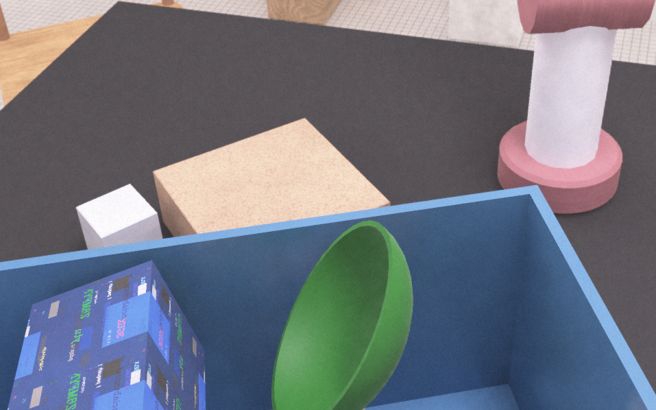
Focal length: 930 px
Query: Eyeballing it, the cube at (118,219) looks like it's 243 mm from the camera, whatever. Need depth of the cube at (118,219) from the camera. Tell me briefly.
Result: Approximately 724 mm.
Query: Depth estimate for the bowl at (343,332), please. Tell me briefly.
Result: I'd estimate 507 mm.
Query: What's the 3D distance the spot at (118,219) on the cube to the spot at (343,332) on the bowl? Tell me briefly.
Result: My estimate is 283 mm.
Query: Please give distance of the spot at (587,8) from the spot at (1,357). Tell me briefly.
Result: About 460 mm.
